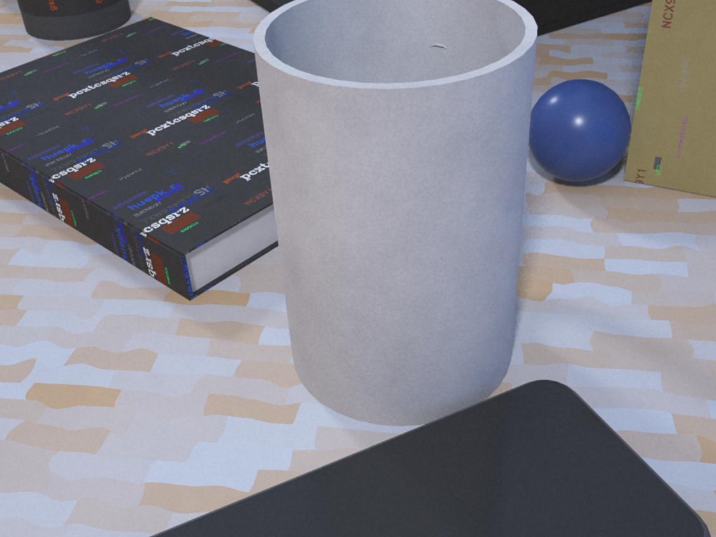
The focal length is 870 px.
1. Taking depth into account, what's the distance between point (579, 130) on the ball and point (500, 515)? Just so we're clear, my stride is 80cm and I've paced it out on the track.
About 17.6cm
